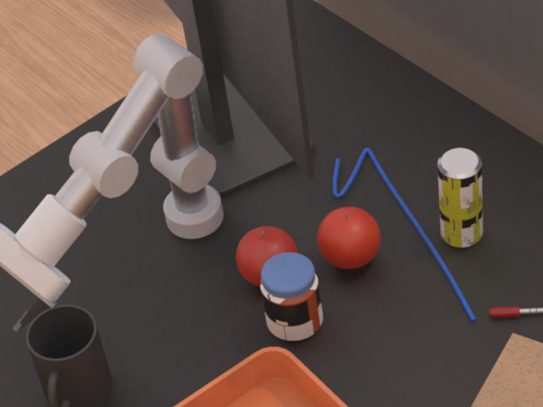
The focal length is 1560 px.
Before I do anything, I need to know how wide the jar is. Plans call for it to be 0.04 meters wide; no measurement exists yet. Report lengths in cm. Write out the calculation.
Depth ≈ 188.5 cm
Edge pixels: (263, 301), (319, 291)
Size in pixels = √((319 − 263)² + (301 − 291)²) = 57 px
Physical size = depth × size in pixels / focal length = 188.5 × 57 / 1560 = 6.9 cm
